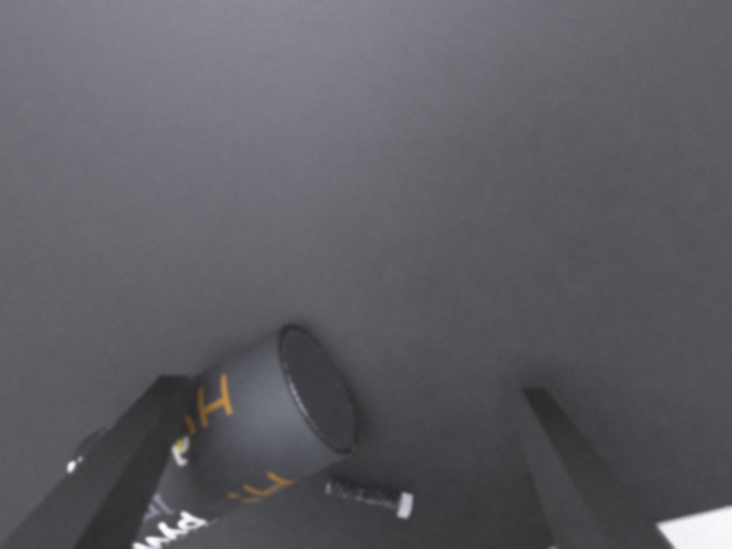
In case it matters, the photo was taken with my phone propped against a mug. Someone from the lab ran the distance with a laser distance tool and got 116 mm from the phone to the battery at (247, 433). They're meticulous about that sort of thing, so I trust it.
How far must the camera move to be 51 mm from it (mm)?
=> It works out to 65 mm.
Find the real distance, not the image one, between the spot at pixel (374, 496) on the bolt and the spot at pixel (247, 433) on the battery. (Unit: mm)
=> I get 53 mm.
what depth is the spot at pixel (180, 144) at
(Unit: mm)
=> The depth is 125 mm.
